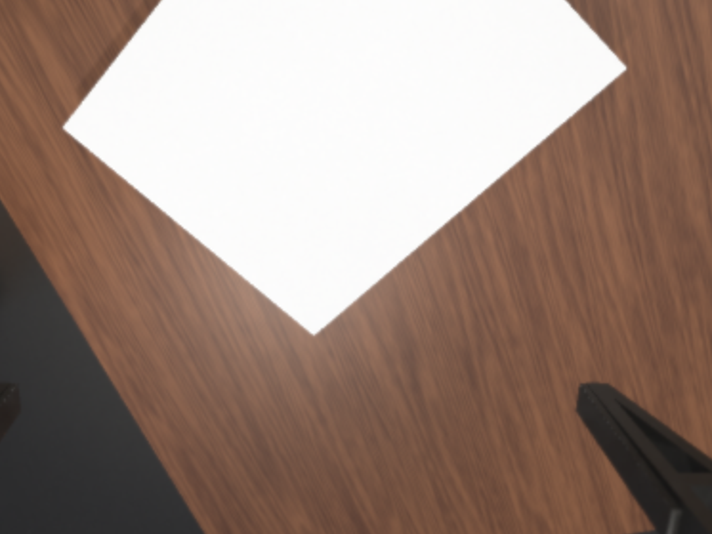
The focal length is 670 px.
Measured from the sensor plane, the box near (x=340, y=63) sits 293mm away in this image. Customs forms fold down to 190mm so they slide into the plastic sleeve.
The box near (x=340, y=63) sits 293mm from the camera.
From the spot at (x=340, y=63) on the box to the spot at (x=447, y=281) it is 137mm.
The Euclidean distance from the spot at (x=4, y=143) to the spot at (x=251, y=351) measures 178mm.
